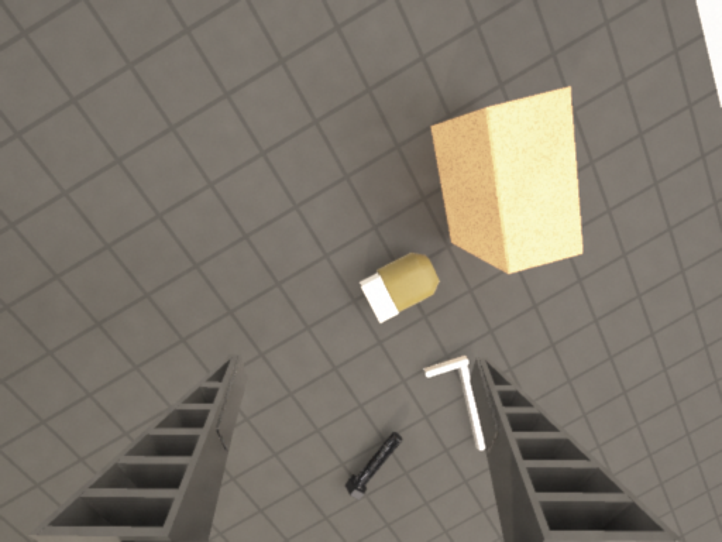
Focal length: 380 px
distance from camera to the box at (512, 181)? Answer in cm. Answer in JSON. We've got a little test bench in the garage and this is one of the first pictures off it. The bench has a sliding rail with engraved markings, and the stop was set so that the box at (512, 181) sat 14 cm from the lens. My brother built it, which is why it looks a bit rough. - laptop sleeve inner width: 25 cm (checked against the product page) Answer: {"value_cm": 14}
